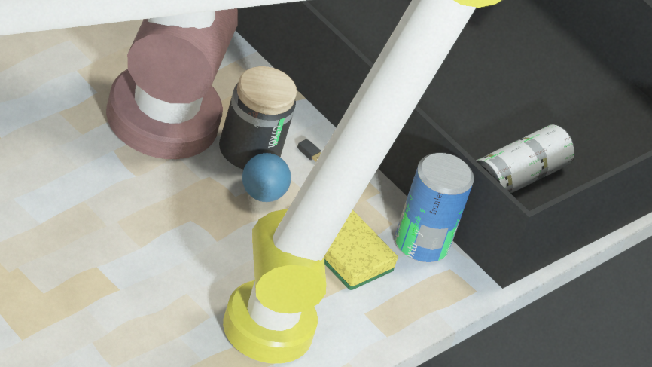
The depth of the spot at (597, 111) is 14.1 ft.
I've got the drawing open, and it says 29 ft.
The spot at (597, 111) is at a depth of 29 ft.
